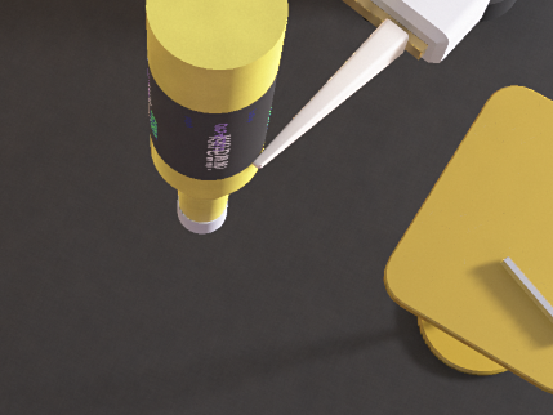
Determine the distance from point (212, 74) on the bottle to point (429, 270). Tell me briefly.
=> Estimated: 9.4 inches.
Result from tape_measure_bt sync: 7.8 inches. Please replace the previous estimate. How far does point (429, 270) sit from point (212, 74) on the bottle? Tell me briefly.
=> I get 7.8 inches.
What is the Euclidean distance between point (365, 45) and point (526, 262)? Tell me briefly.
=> I get 5.4 inches.
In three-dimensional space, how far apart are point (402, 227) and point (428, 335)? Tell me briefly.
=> 2.9 inches
